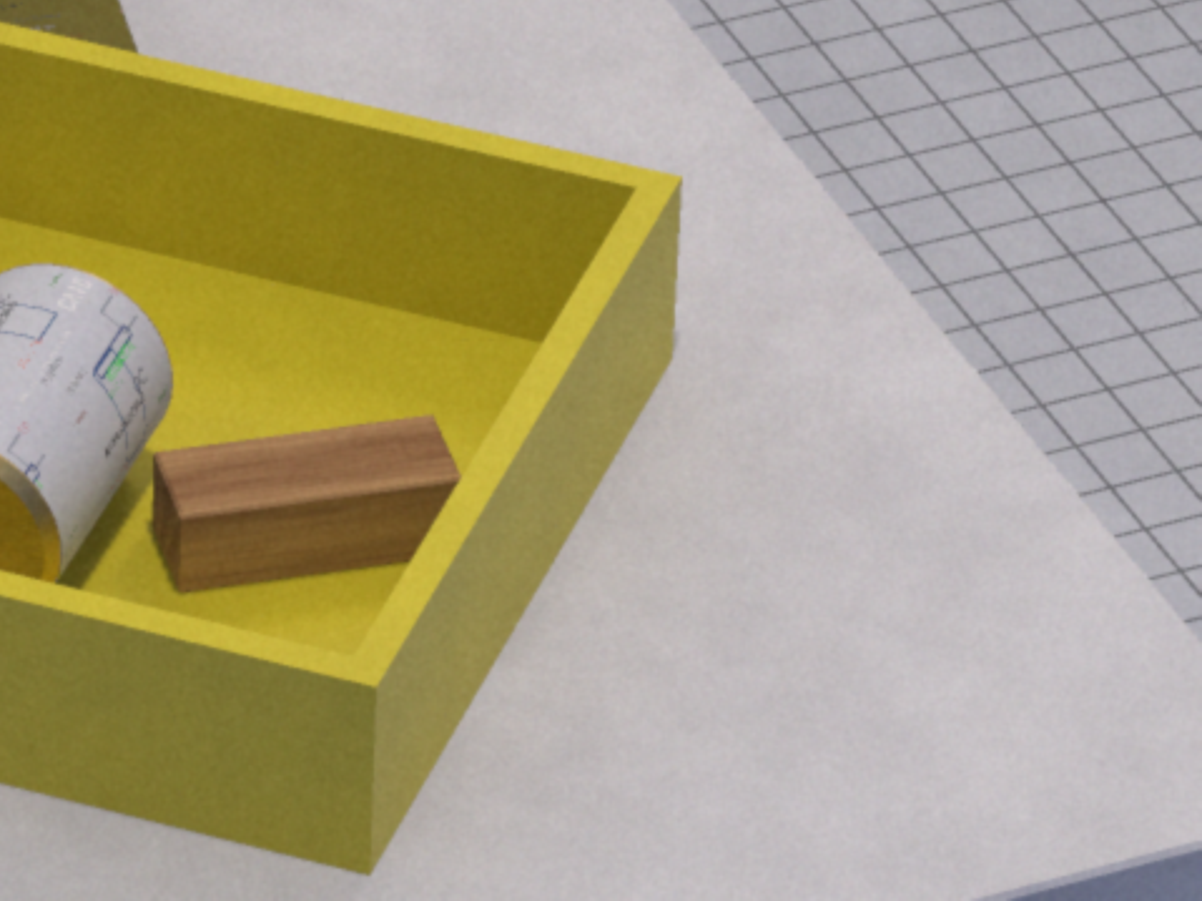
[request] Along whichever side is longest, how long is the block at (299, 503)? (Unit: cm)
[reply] About 10 centimeters.
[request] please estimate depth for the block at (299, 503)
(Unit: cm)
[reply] About 329 centimeters.
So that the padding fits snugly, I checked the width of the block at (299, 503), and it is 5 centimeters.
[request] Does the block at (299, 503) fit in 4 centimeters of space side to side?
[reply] No.
